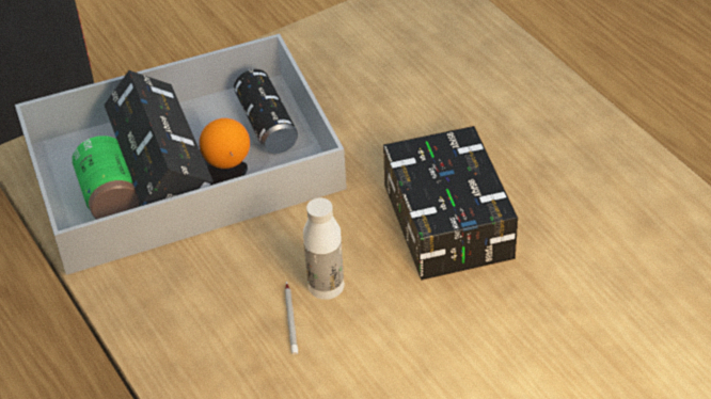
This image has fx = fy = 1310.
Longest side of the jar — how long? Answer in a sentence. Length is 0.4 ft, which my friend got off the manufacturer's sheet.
The overall length of the jar works out to 0.4 ft.
